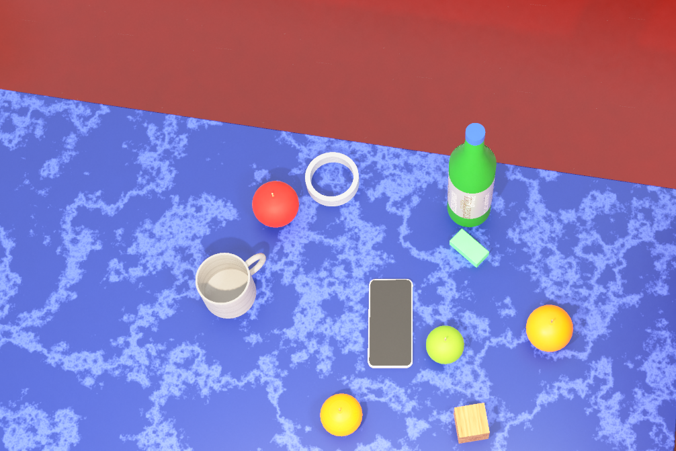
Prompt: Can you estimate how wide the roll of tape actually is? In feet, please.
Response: 0.3

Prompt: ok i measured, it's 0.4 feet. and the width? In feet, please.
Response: 0.4

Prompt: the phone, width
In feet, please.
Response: 0.3

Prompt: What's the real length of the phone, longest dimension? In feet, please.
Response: 0.6

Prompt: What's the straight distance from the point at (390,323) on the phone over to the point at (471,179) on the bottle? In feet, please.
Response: 1.2

